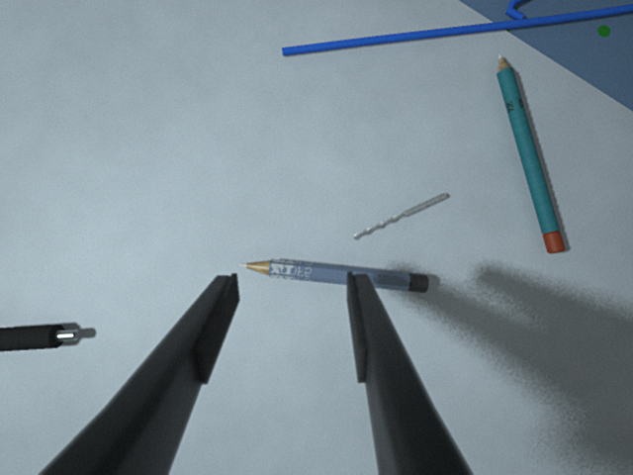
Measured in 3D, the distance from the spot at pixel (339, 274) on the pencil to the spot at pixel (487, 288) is 8.2 centimetres.
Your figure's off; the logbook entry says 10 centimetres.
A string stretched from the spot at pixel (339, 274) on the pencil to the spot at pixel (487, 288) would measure 10 centimetres.
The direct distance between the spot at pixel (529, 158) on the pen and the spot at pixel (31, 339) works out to 34.1 centimetres.
